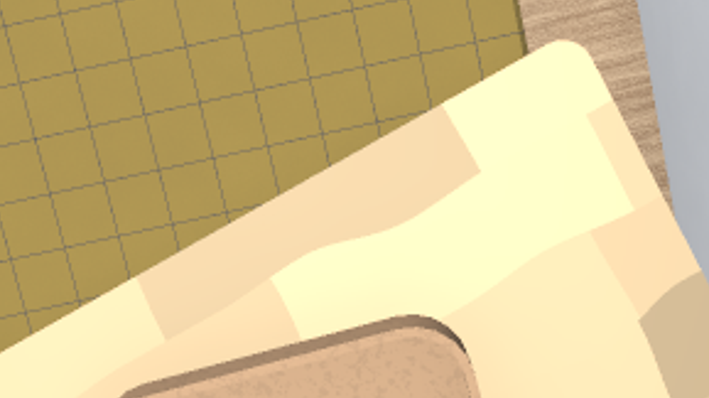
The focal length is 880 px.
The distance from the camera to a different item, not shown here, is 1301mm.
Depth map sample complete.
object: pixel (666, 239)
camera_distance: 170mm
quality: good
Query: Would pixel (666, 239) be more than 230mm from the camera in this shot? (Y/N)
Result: N
